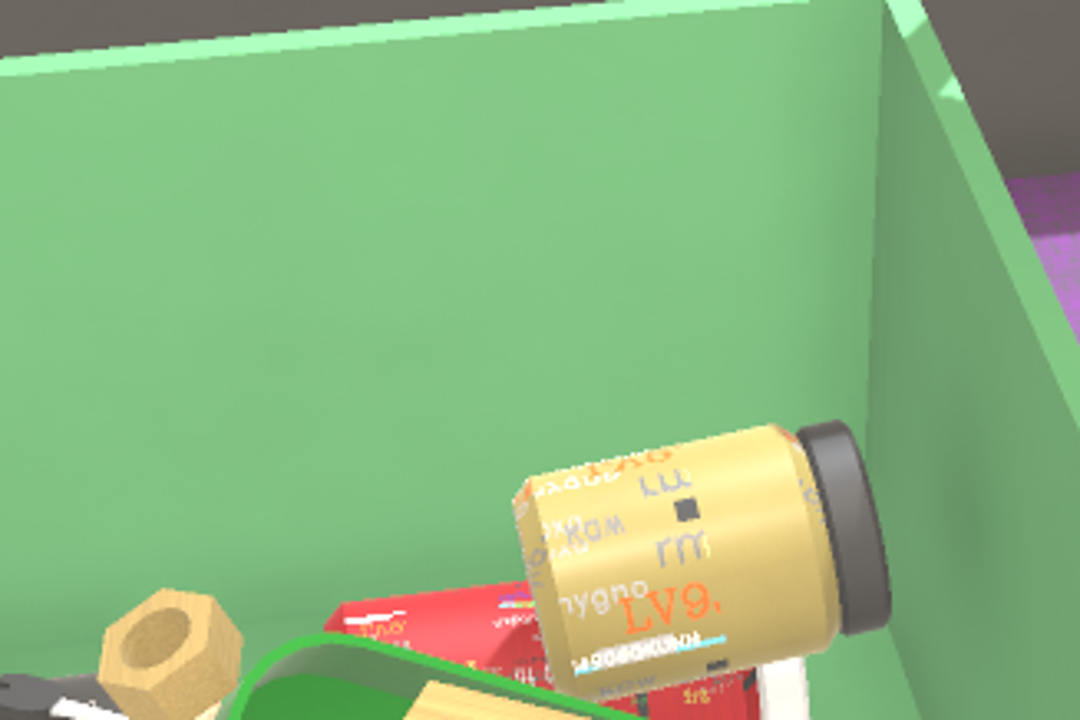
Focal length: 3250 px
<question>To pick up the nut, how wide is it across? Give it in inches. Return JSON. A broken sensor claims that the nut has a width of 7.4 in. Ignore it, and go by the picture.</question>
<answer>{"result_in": 1.4}</answer>
